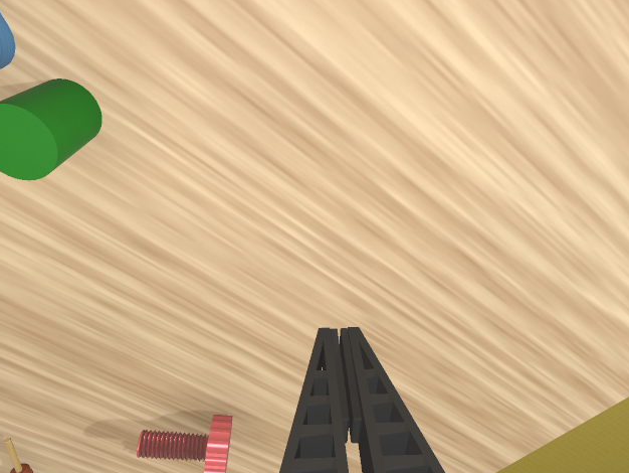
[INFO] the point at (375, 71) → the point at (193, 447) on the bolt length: 290 mm.
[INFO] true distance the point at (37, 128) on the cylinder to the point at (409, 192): 185 mm.
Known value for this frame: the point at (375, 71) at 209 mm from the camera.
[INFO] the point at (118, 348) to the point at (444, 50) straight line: 275 mm.
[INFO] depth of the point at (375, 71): 209 mm.
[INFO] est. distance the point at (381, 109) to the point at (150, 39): 115 mm.
